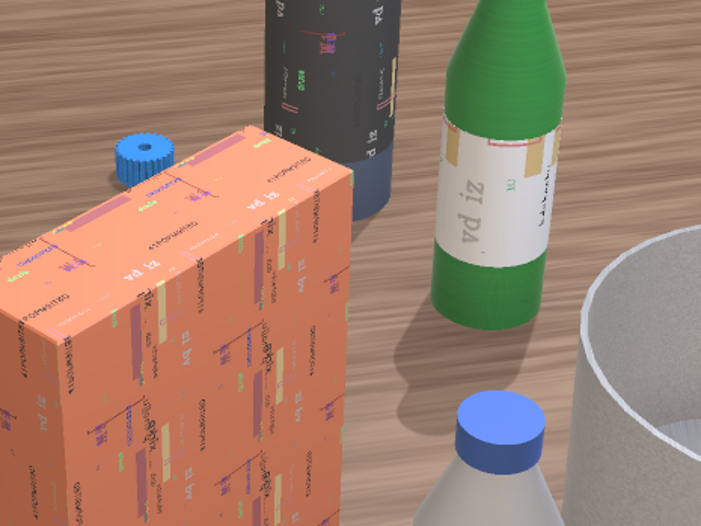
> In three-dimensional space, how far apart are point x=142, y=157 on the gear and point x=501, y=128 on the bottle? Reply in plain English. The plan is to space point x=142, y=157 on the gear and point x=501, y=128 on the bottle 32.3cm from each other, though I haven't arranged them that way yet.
Just about 26cm.
